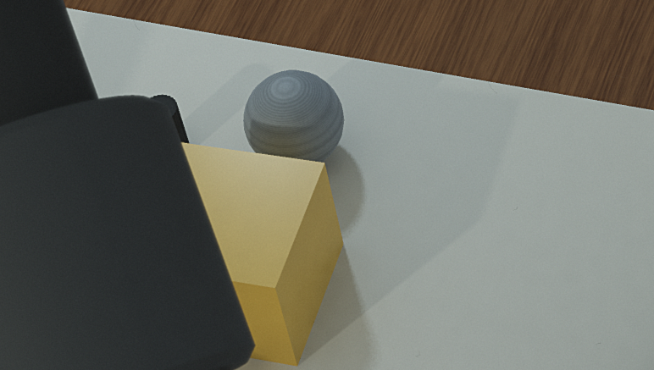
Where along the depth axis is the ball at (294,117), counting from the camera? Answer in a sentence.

The range from the camera to the ball at (294,117) is 823mm.

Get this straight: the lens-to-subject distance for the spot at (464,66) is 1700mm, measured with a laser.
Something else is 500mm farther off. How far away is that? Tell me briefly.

Going by the figure you gave, it's 2200mm.

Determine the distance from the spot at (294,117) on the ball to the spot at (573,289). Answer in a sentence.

The vector from the spot at (294,117) on the ball to the spot at (573,289) has a length of 132mm.

